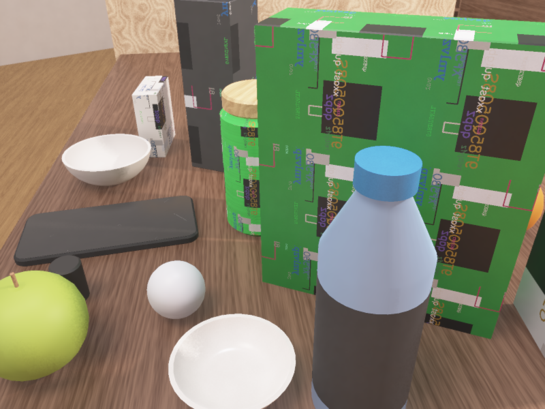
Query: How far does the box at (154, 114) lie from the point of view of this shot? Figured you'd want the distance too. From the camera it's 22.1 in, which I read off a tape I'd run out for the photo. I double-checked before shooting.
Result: 22.1 in.
